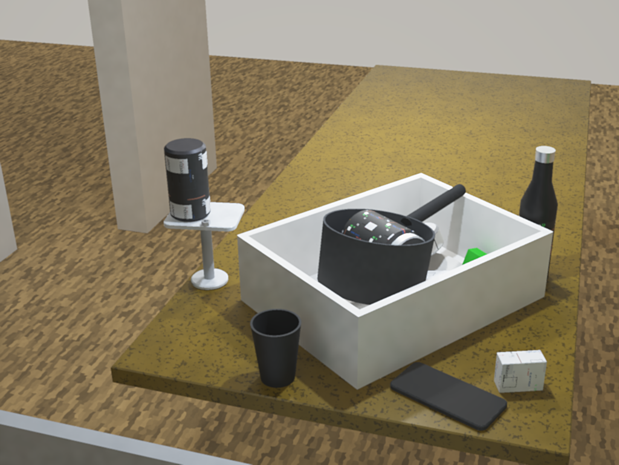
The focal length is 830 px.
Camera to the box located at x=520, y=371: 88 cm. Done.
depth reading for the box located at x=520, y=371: 88 cm
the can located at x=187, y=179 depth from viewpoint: 101 cm
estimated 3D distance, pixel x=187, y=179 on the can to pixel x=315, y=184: 40 cm
